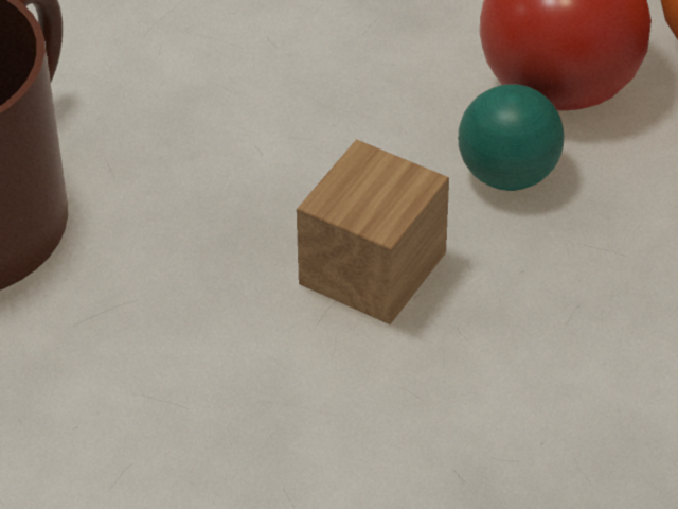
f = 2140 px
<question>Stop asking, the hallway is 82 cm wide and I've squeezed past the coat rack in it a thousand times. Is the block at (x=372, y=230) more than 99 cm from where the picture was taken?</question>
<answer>no</answer>
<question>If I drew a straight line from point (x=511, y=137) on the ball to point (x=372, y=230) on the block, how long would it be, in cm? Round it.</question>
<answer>8 cm</answer>
